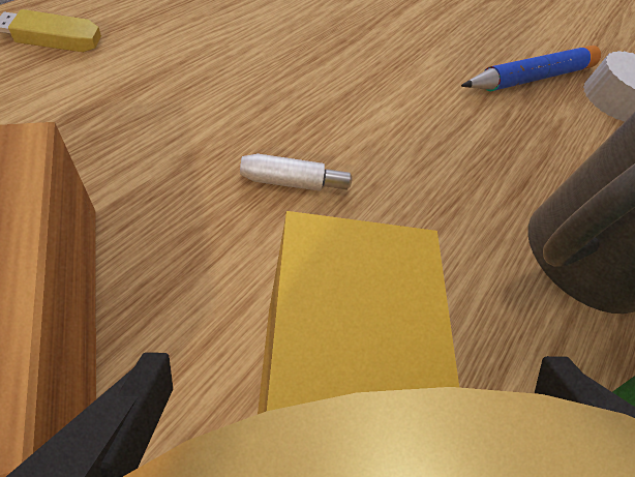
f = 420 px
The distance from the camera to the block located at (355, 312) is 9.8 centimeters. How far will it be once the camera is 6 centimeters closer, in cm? 3.8 centimeters
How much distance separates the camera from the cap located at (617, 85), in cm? Approx. 26.7 centimeters
